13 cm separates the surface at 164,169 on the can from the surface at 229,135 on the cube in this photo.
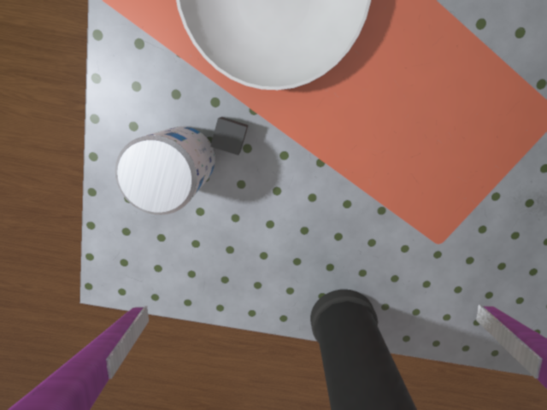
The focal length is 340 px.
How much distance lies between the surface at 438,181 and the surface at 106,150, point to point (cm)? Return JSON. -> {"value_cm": 55.5}
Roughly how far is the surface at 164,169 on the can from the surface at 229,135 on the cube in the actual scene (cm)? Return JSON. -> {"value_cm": 13}
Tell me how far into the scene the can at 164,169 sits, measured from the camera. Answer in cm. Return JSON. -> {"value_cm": 41.4}
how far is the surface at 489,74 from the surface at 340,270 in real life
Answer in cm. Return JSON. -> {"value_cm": 39.7}
